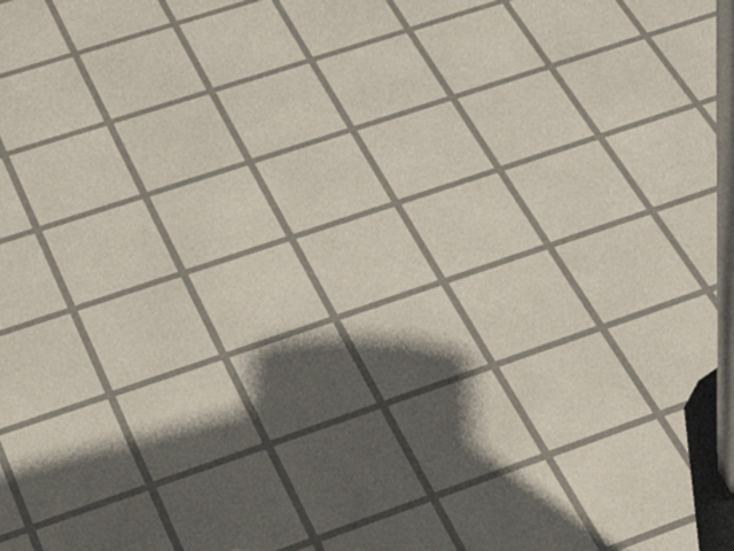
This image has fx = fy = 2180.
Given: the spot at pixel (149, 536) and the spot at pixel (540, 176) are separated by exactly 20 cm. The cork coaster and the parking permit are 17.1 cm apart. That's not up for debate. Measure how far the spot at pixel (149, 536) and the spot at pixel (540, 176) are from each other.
20 cm
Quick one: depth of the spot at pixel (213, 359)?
72.6 cm
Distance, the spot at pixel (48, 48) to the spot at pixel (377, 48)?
12.5 cm
